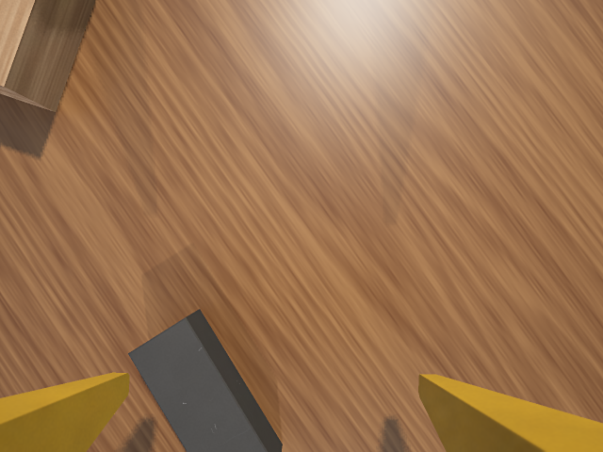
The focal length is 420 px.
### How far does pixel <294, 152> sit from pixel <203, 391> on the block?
Around 11 centimetres

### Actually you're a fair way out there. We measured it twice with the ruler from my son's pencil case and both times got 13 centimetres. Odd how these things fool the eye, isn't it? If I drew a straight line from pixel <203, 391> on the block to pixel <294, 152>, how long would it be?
13 centimetres

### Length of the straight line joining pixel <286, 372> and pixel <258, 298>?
Around 4.2 centimetres

